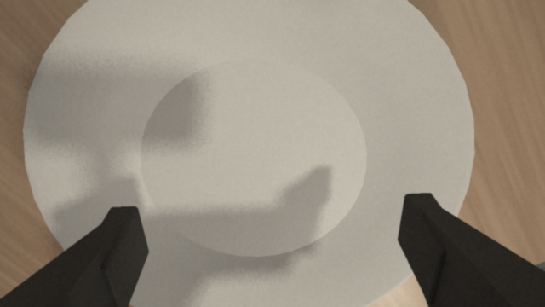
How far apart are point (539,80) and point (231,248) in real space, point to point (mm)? Approximately 178 millimetres
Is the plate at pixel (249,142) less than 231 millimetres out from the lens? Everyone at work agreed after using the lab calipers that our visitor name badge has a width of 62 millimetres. Yes
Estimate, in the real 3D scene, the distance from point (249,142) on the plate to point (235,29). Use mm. Approximately 54 millimetres
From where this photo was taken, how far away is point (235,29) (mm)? Approximately 148 millimetres
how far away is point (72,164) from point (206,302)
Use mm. Approximately 106 millimetres
